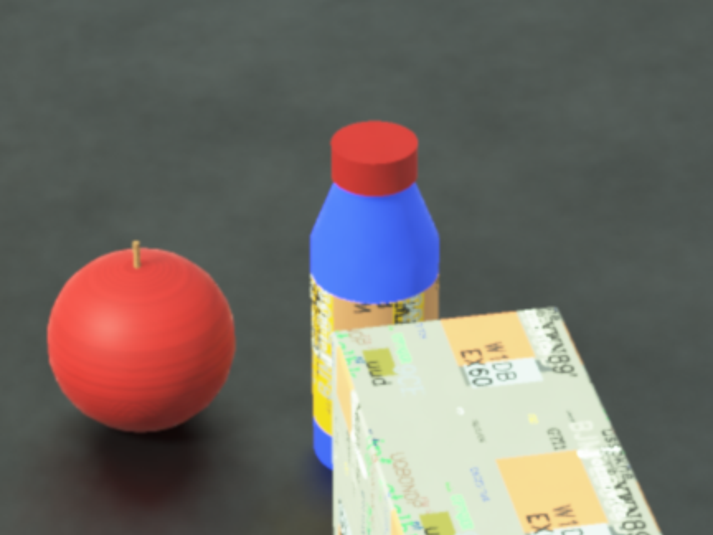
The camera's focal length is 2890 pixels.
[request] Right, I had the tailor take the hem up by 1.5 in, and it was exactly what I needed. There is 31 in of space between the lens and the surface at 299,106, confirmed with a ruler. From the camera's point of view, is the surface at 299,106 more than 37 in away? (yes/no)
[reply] No.
